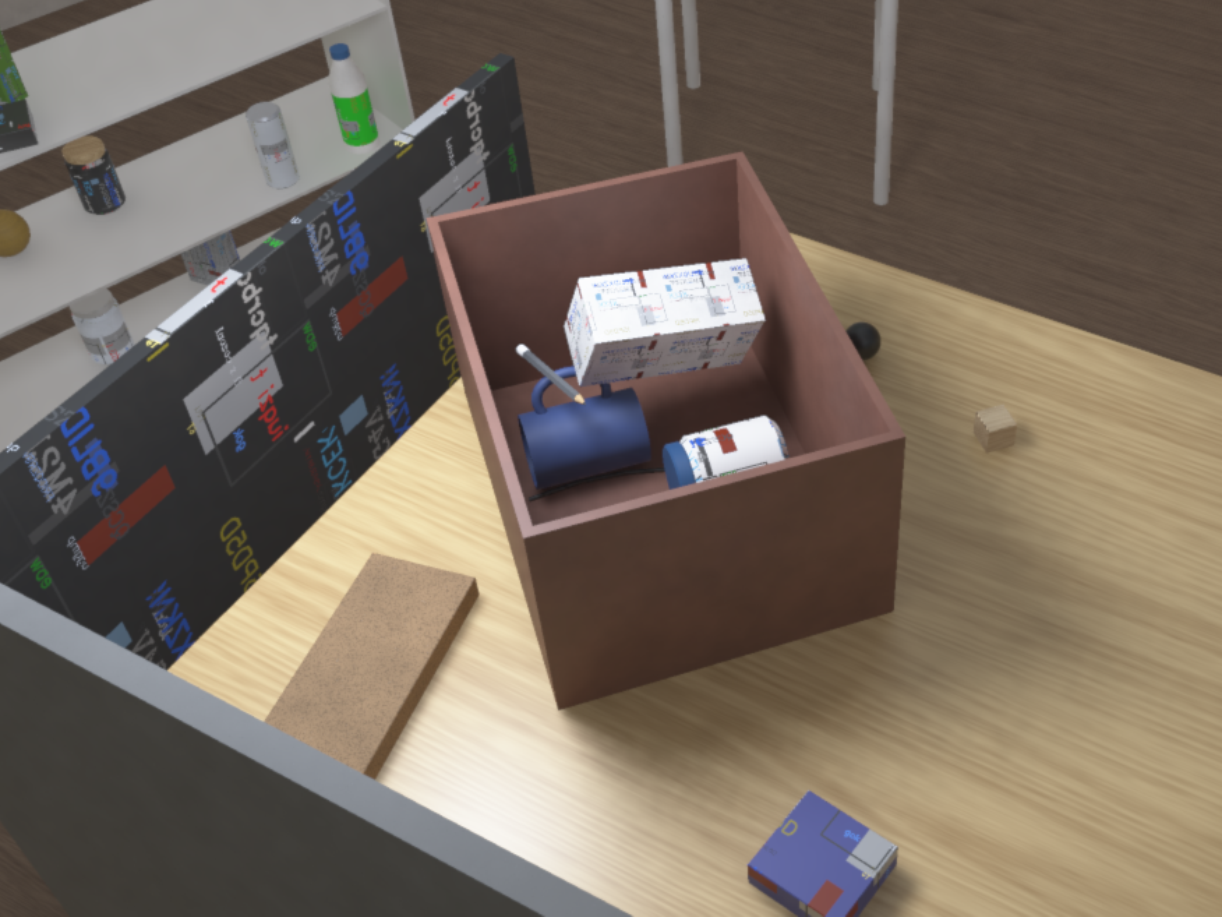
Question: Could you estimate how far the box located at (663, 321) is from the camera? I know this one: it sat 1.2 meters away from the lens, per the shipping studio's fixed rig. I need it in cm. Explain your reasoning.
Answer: Distance from the camera: about 120.0 cm, as given
Answer: 120.0 cm
